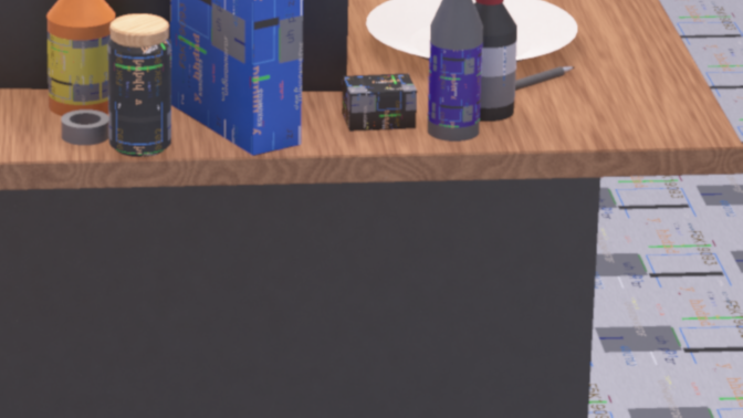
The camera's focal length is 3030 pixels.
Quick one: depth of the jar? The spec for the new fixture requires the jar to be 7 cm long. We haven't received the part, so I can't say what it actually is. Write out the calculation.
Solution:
Actual size ≈ 14.0 cm
Endpoints: (139, 14), (139, 156)
Size in pixels = 156 - 14 = 142 px
Depth = focal length × actual size / size in pixels = 3030 × 14.0 / 142 = 298.7 cm
